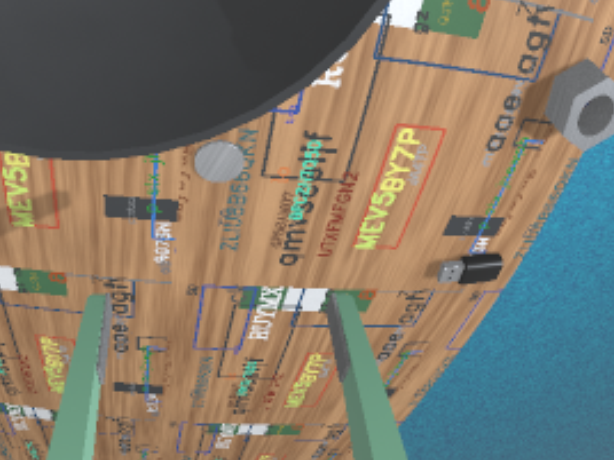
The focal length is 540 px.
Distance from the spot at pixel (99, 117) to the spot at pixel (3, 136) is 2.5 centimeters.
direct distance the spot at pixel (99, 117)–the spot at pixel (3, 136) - 2.5 centimeters
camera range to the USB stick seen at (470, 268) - 24.4 centimeters
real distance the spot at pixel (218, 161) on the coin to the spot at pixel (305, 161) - 3.2 centimeters
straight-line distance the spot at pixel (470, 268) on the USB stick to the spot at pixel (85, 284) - 17.5 centimeters
